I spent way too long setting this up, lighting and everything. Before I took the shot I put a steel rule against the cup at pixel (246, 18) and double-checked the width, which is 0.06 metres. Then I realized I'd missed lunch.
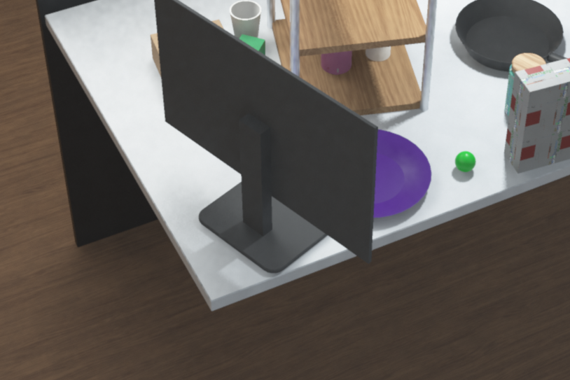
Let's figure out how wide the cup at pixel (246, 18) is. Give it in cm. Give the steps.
True size ≈ 6.0 cm (from the question)
No estimate is needed, so the answer is 6.0 cm.
